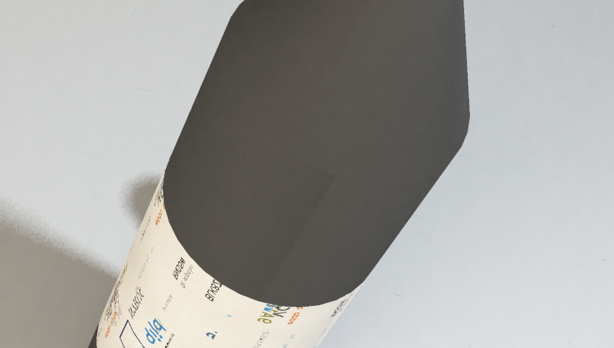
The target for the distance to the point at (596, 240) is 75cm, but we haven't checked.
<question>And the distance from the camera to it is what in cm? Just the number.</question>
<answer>73.6</answer>
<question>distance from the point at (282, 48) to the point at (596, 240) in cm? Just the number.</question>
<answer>41.5</answer>
